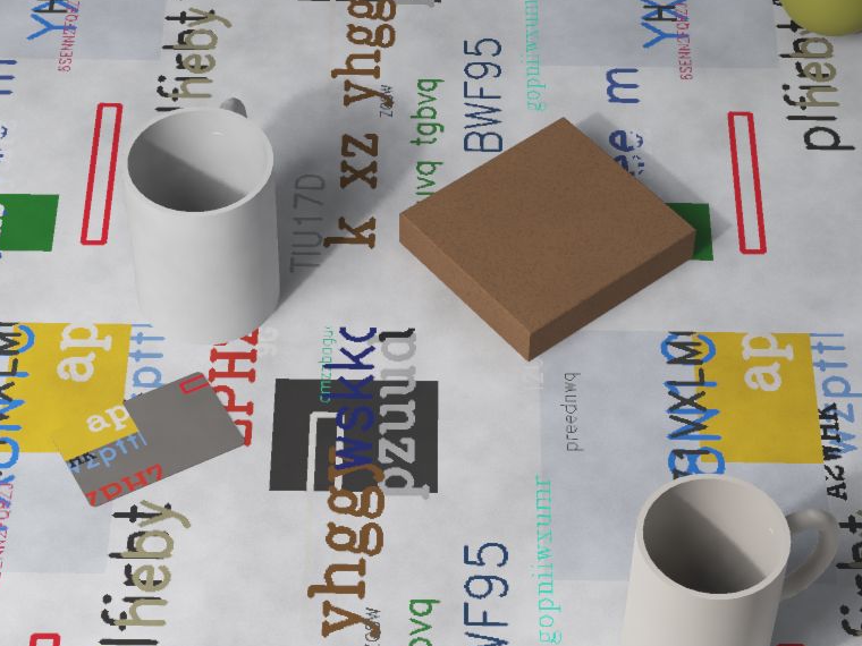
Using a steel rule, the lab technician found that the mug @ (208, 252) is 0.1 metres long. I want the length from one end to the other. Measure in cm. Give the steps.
Actual span = 10.0 cm (your figure)
So the length is 10.0 cm.
